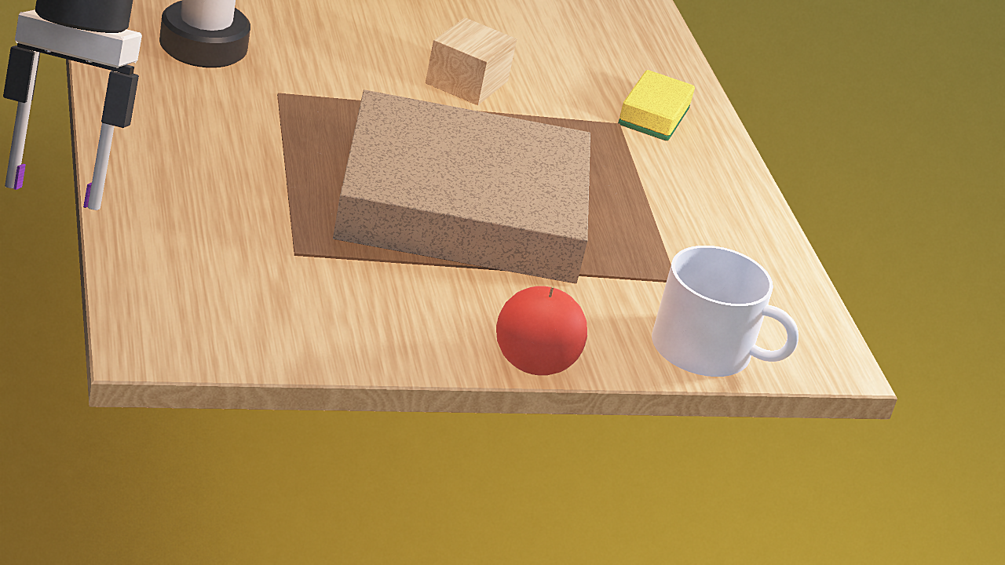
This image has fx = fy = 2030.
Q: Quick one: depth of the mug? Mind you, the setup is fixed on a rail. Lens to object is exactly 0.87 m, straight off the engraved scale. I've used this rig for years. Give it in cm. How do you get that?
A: Depth ≈ 87.0 cm (from the question)
No estimate is needed, so the answer is 87.0 cm.
